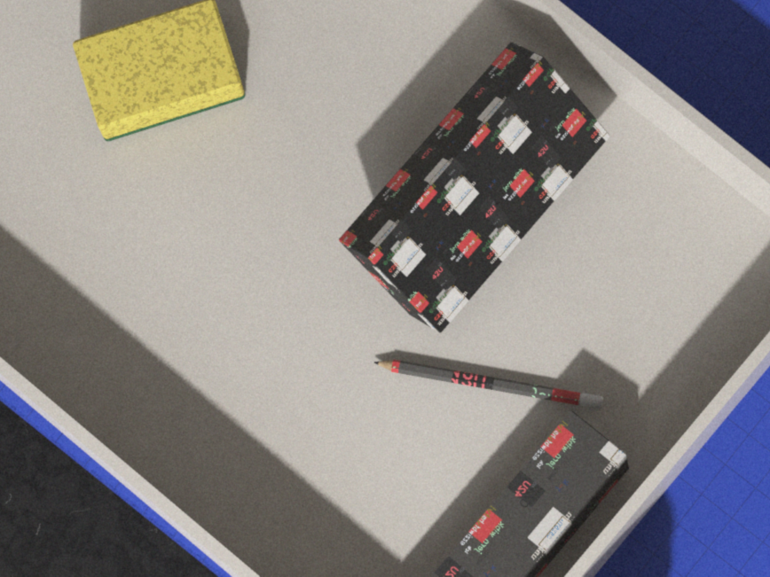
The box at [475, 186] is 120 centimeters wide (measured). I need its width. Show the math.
120 centimeters can't be right, so I'll go by the picture.
Depth ≈ 212.1 cm
Opposite edges: (425, 141), (528, 230)
Size in the image = √((528 − 425)² + (230 − 141)²) = 136 px
Focal length ≈ 3400 px
Real size = depth × size in the image / focal length = 212.1 × 136 / 3400 = 8.5 cm
